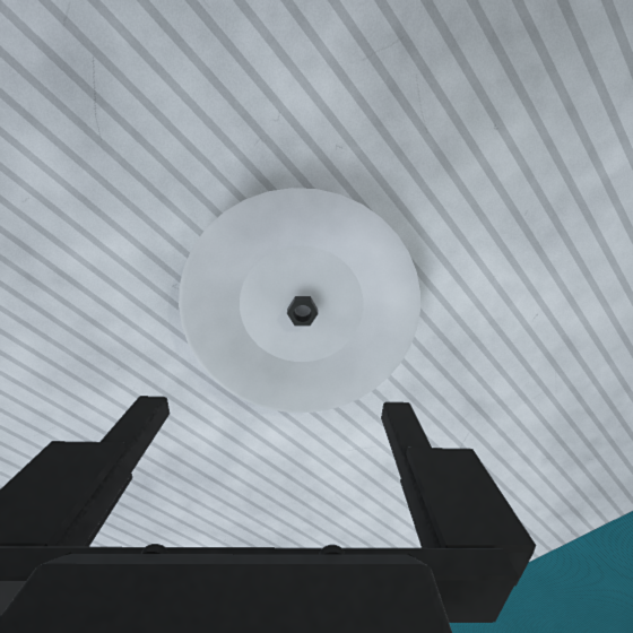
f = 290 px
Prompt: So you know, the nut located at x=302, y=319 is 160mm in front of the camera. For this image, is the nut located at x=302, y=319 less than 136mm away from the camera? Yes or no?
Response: no

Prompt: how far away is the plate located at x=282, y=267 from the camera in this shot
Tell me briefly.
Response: The depth is 152mm.

